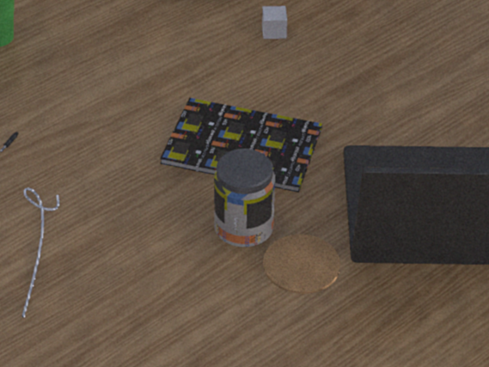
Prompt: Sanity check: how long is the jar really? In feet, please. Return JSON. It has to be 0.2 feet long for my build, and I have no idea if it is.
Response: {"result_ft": 0.4}

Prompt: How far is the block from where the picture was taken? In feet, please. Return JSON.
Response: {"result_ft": 6.6}

